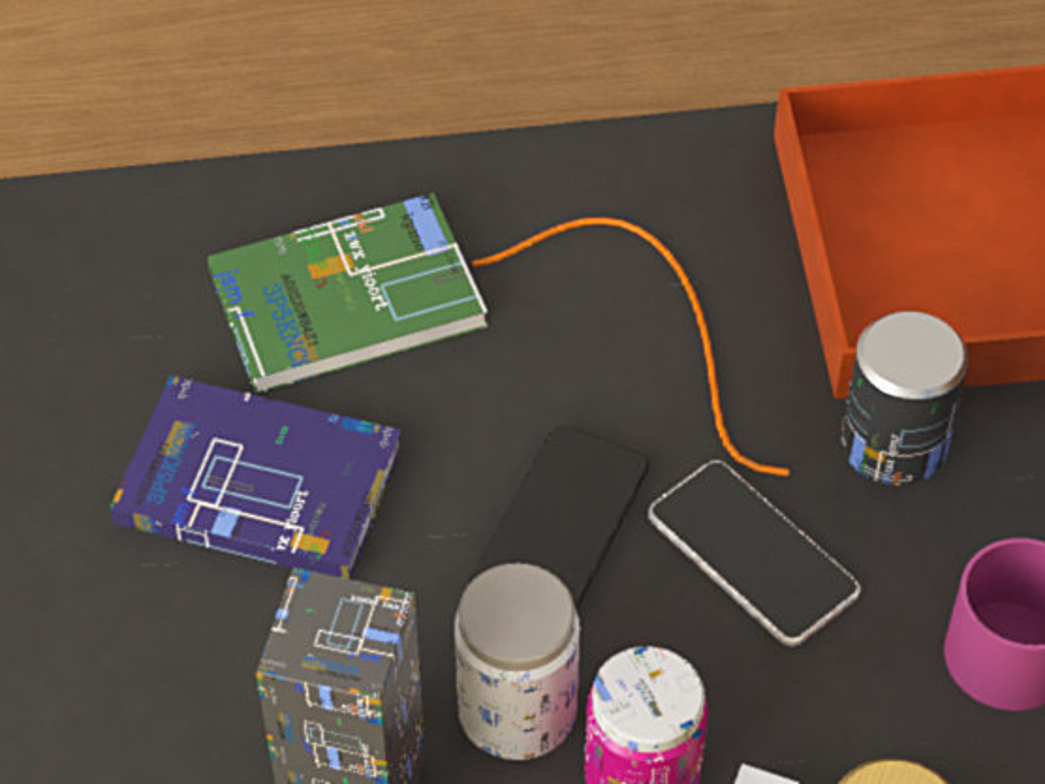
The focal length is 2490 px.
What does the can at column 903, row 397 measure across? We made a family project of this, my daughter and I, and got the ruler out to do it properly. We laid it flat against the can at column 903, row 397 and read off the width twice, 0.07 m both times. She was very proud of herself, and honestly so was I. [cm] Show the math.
True size = 7.0 cm, as given
So the width is 7.0 cm.
